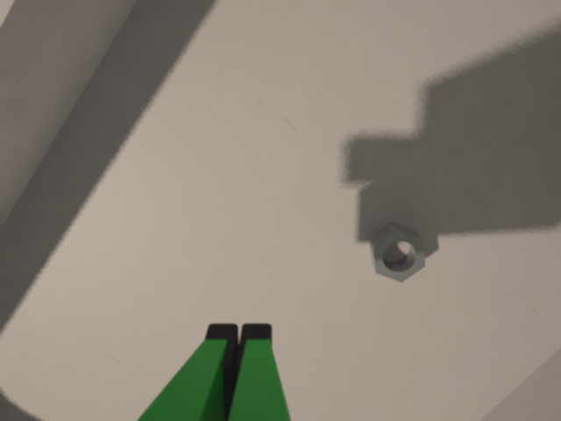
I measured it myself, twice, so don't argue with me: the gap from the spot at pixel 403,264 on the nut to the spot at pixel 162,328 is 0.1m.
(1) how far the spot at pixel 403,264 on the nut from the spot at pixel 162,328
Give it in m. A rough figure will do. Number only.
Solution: 0.1
